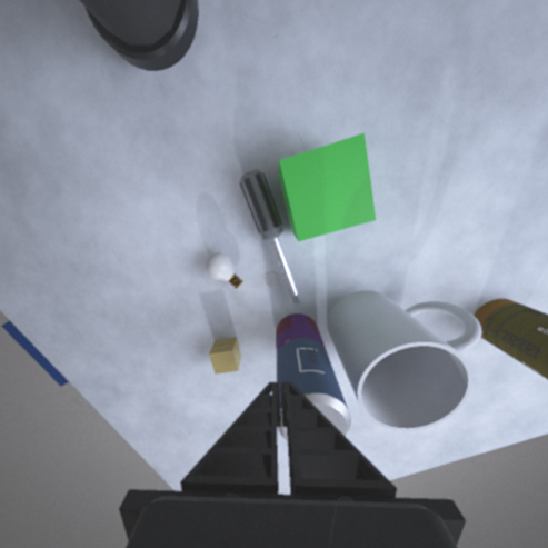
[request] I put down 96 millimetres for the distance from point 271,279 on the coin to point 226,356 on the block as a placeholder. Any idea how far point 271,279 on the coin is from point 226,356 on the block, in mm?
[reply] 105 millimetres or so.
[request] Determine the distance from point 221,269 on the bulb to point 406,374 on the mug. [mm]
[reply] Looks like 220 millimetres.
